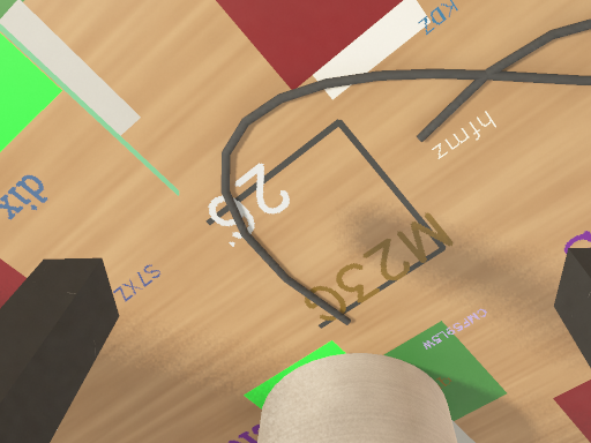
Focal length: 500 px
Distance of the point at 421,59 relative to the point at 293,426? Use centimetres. 15 centimetres
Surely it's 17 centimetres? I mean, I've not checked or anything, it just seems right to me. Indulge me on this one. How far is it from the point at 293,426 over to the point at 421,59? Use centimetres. 15 centimetres
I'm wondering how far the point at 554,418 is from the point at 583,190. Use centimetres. 13 centimetres
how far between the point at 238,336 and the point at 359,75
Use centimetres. 12 centimetres
